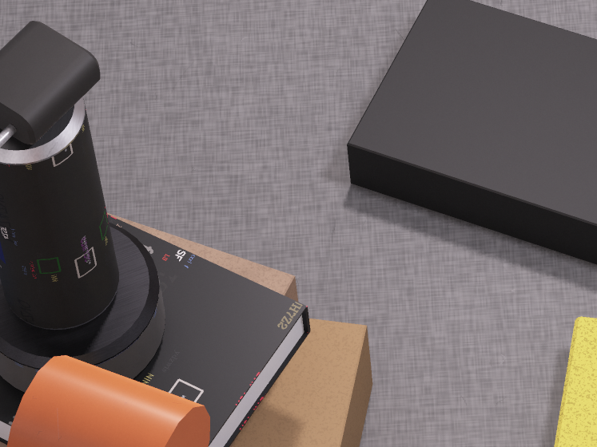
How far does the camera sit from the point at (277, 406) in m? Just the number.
1.6
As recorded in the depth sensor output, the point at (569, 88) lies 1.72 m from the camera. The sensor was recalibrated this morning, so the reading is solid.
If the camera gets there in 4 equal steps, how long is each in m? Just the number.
0.43
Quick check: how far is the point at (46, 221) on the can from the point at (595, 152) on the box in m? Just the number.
0.36
